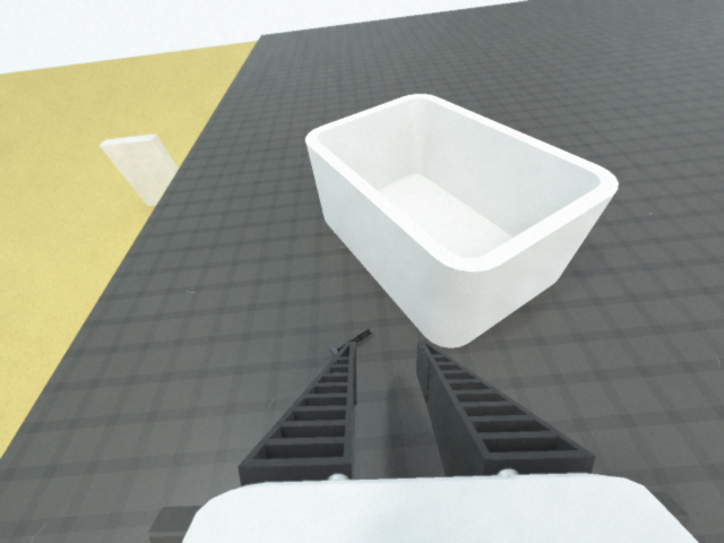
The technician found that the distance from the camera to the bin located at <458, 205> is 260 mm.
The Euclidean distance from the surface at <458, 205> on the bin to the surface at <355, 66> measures 419 mm.
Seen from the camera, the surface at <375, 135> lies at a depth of 247 mm.
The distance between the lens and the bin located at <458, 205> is 260 mm.
